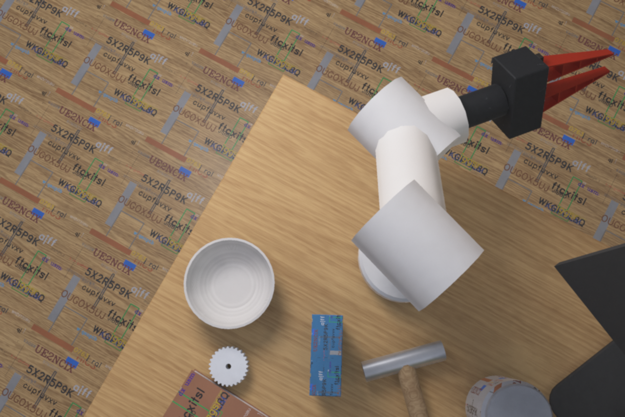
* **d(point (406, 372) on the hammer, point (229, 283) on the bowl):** 0.267 m
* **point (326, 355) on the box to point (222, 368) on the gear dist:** 0.203 m
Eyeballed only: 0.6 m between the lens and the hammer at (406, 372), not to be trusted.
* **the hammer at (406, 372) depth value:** 0.981 m
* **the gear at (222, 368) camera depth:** 0.991 m
